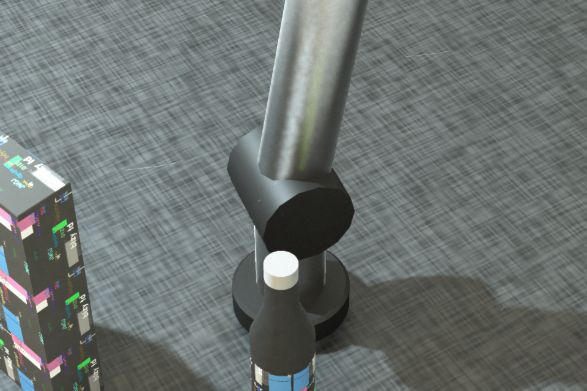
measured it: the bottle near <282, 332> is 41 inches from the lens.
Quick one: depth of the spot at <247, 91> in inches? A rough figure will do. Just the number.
57
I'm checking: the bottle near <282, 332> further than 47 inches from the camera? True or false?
false
